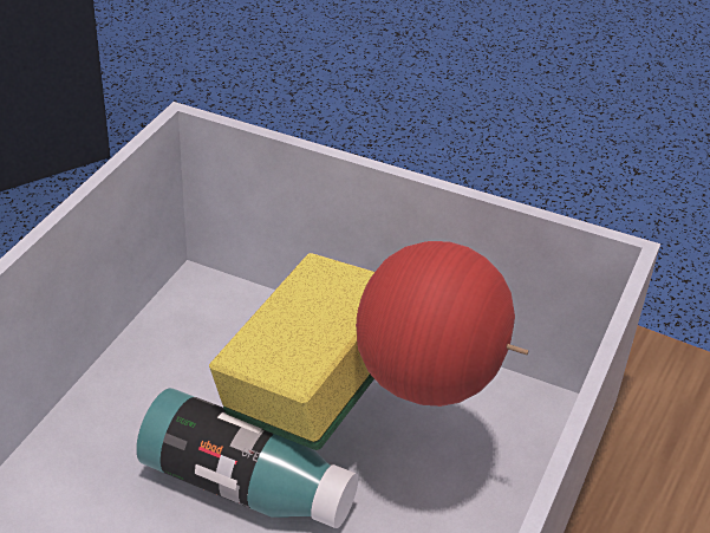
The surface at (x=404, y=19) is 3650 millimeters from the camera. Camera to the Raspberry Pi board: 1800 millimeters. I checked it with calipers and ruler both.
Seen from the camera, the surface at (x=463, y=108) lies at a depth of 3265 millimeters.
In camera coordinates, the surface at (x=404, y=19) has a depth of 3650 millimeters.
